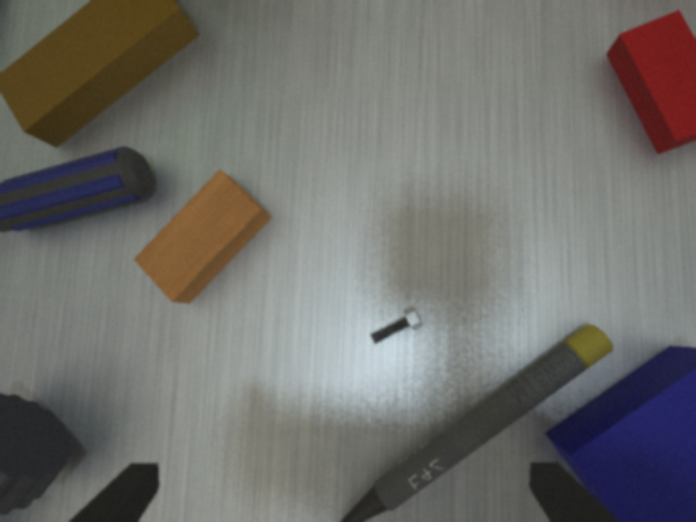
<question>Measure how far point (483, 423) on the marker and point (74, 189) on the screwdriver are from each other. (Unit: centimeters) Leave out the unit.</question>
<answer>19.1</answer>
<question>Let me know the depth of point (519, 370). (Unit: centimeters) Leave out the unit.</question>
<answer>17.7</answer>
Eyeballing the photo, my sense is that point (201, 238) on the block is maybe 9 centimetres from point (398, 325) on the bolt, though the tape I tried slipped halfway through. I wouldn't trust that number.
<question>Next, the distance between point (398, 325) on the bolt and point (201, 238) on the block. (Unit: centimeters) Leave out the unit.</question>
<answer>8.9</answer>
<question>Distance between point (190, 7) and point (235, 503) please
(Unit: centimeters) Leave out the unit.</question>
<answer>23.1</answer>
